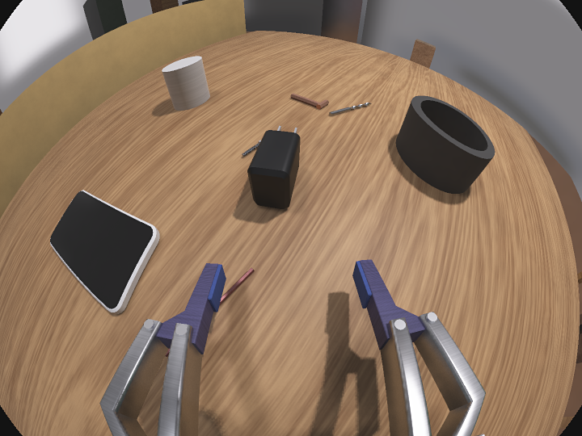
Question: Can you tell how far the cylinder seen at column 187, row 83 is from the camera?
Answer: approximately 198 mm

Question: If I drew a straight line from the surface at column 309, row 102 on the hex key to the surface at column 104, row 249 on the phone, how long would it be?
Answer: approximately 246 mm

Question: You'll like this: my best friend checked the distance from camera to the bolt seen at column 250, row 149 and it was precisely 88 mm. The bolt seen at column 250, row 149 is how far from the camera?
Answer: 88 mm

